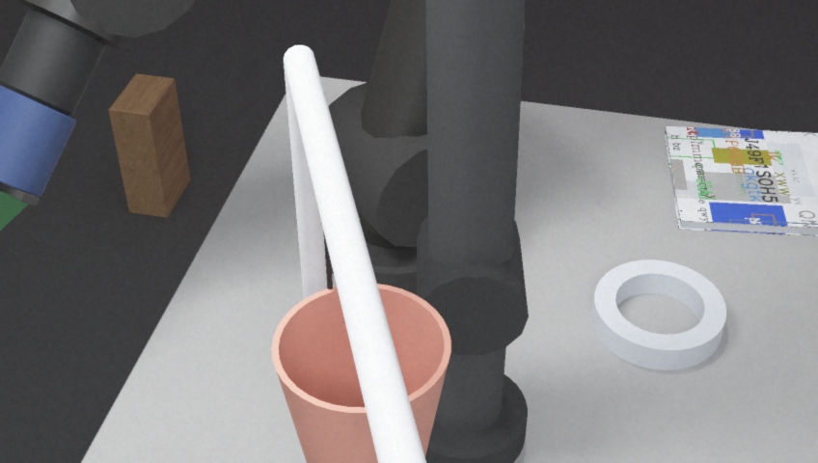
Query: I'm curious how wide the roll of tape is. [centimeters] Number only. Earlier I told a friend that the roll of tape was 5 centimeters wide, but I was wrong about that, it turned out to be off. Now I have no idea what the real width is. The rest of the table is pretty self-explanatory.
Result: 10.9
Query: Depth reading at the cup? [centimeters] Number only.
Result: 55.1
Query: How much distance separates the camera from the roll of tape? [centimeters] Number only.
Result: 94.3
